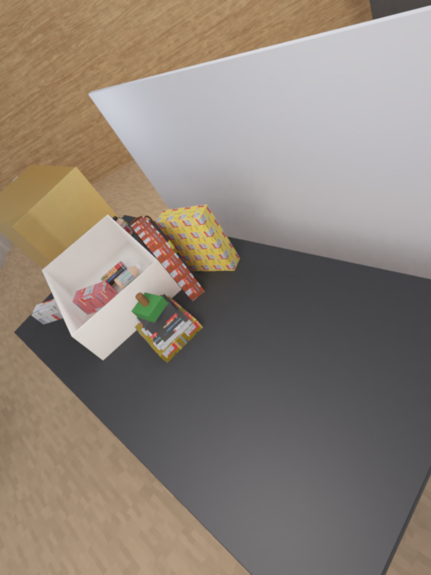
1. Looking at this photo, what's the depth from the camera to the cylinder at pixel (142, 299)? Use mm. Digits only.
1246
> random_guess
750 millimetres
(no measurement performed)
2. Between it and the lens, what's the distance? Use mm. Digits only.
1246
